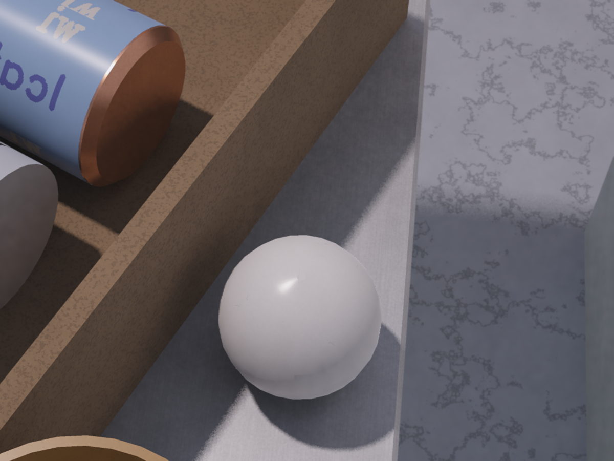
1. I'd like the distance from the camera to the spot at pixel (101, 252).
48.8 cm
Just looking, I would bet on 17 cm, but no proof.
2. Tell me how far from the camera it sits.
48.8 cm
